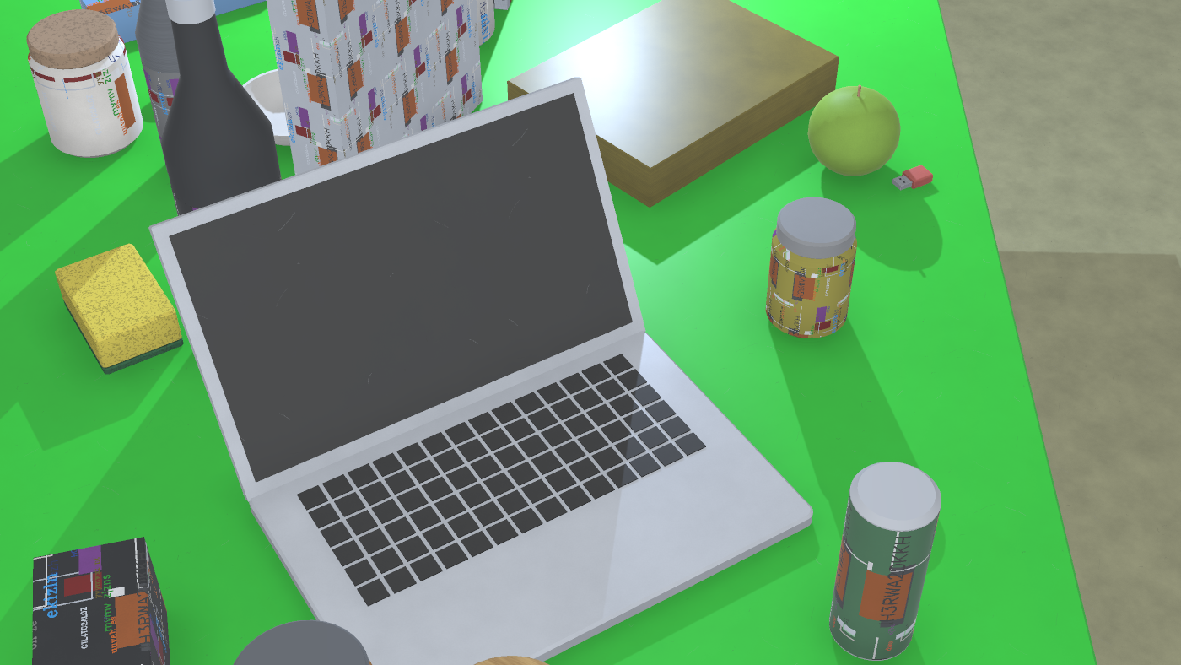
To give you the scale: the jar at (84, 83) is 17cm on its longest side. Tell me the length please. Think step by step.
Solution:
True size = 17.0 cm (your figure)
So the length is 17.0 cm.
